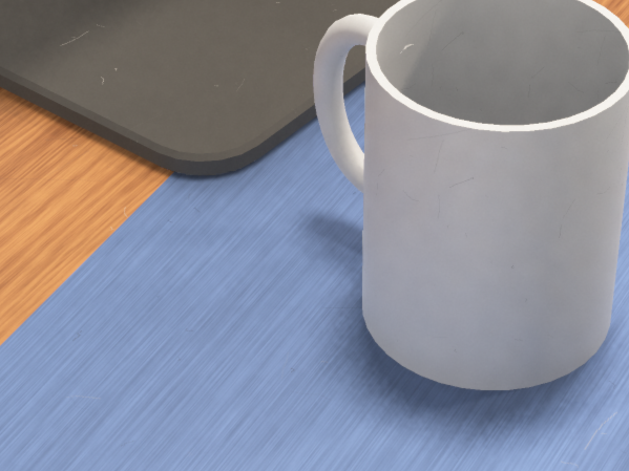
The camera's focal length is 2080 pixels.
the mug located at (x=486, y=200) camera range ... 61 cm.
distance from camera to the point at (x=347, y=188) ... 74 cm.
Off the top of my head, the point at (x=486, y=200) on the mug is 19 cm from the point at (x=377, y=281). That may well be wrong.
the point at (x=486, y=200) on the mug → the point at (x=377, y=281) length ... 6 cm.
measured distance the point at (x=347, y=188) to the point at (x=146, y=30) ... 12 cm.
